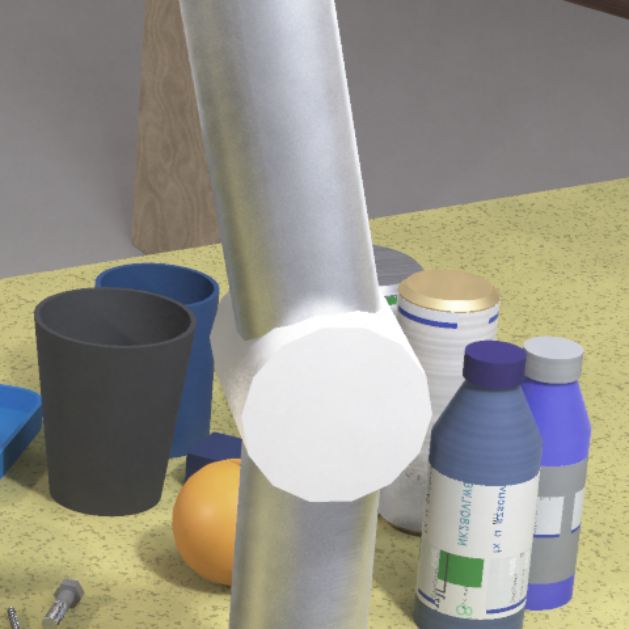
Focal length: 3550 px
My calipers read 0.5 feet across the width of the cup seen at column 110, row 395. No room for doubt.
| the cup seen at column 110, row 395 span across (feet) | 0.5 |
